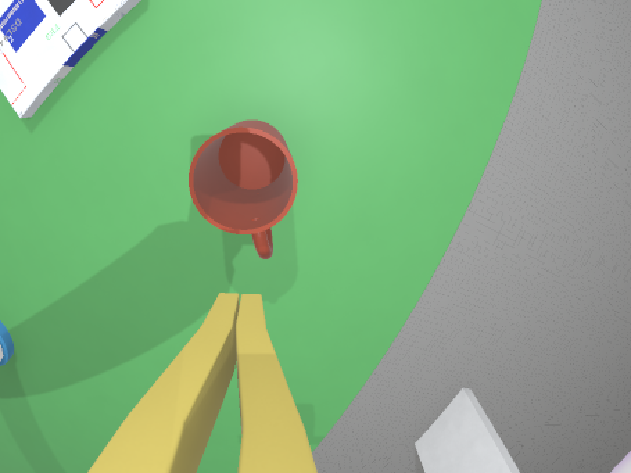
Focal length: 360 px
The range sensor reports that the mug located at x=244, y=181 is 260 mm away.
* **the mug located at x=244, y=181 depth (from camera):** 260 mm
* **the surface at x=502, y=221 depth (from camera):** 914 mm
